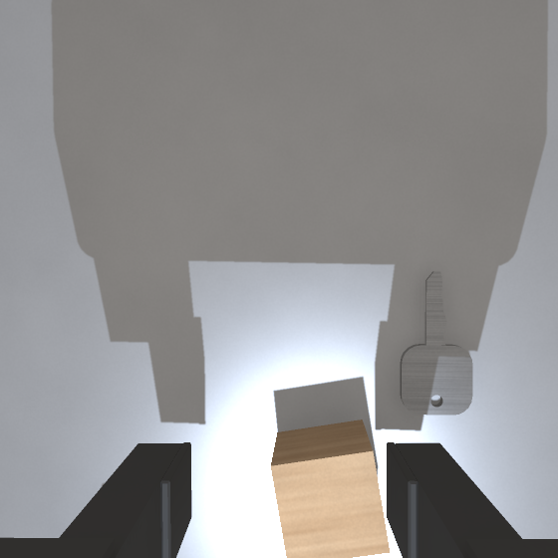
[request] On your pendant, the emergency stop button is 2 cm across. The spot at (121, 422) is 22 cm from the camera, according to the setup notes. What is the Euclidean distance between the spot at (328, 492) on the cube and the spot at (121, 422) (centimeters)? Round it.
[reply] approximately 10 cm
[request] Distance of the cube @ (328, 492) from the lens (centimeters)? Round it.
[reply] approximately 18 cm
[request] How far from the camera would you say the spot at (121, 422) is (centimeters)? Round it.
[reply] 22 cm
